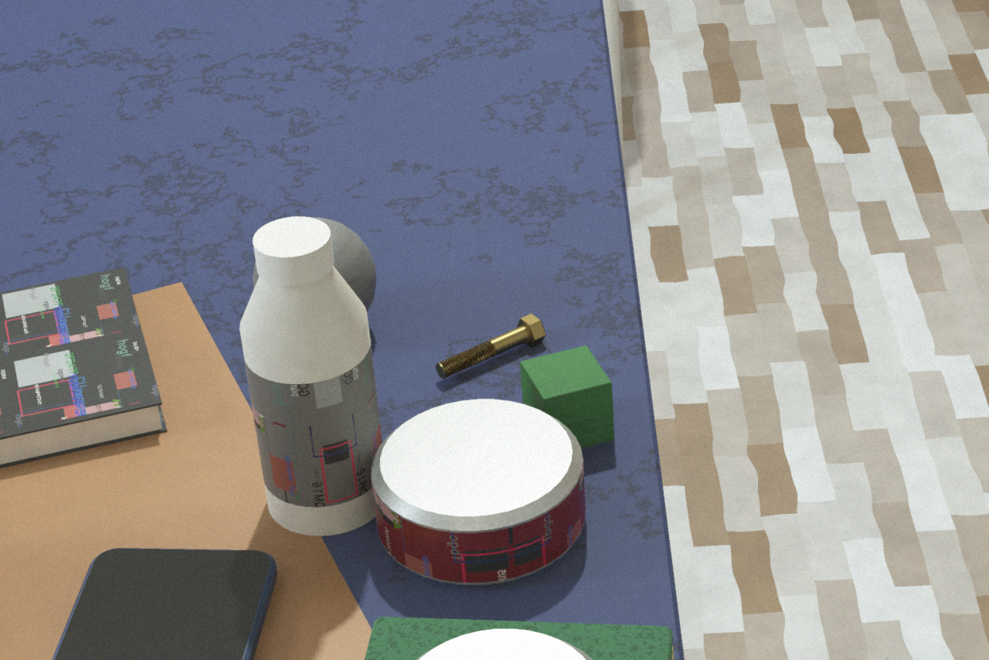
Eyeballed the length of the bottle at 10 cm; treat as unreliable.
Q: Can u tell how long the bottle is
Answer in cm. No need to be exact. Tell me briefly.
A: 13 cm end to end.
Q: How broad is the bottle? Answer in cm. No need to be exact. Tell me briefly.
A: Looks like 5 cm.
